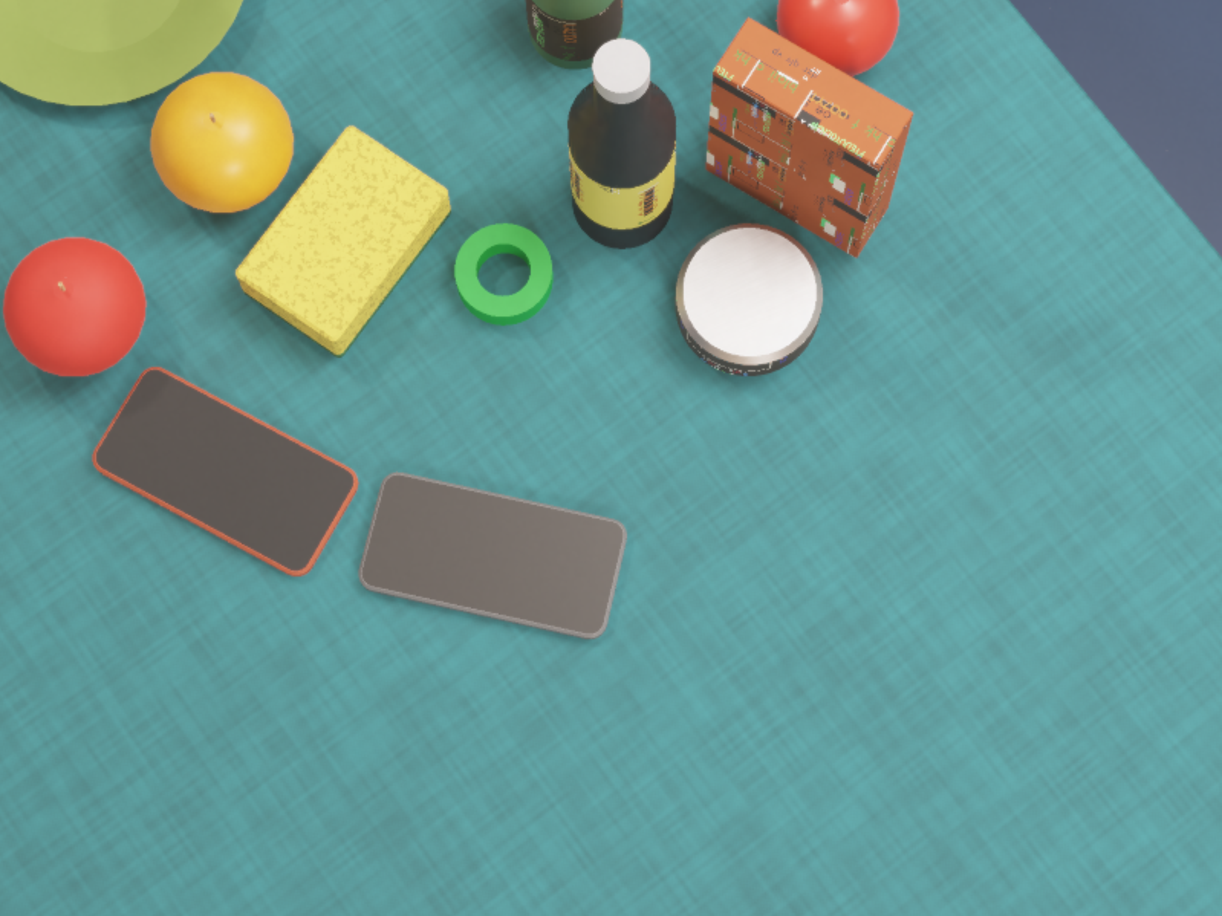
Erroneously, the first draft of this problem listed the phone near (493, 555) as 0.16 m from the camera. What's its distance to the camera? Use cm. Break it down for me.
Real span ≈ 14.3 cm
Edges: (370, 528), (615, 582)
Span in pixels = √((615 - 370)² + (582 - 528)²) = 251 px
Focal length ≈ 3030 px
Depth = focal length × real span / span in pixels = 3030 × 14.3 / 251 = 172.6 cm
